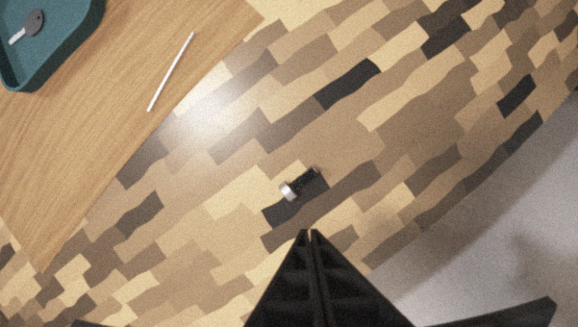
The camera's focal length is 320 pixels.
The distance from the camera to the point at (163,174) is 0.25 metres.
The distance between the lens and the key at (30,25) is 0.225 metres.
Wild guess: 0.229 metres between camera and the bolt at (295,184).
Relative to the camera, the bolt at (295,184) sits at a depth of 0.24 metres.
